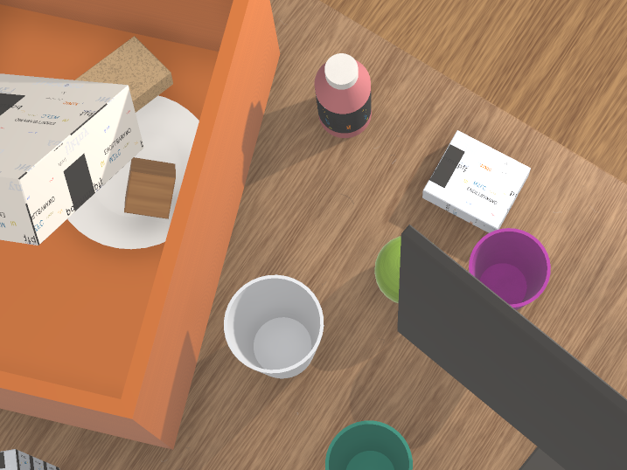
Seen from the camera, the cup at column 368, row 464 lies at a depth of 1301mm.
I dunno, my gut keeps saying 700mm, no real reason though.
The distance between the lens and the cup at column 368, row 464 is 1301mm.
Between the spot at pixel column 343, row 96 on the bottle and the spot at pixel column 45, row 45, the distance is 325mm.
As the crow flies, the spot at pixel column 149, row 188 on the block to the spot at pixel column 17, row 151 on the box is 214mm.
